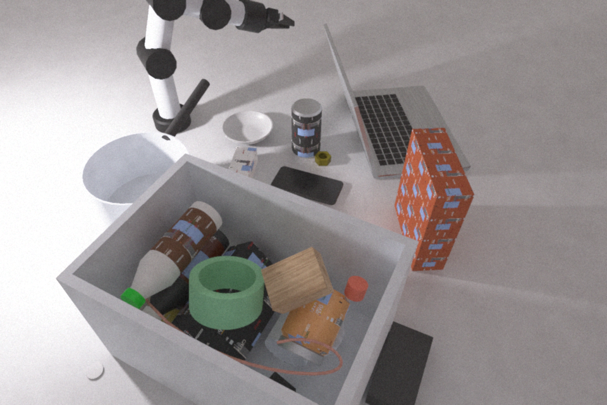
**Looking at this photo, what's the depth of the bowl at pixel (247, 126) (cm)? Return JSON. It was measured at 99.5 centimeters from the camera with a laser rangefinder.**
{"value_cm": 99.5}

